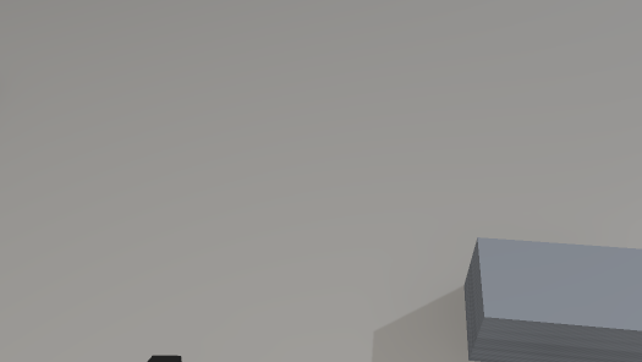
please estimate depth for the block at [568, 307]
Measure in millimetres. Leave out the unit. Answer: 159
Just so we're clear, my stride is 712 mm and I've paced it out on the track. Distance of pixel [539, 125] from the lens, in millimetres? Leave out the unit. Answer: 262
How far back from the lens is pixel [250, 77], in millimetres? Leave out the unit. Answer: 302
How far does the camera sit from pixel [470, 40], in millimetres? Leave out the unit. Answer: 317
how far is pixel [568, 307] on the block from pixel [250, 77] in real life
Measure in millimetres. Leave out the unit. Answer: 208
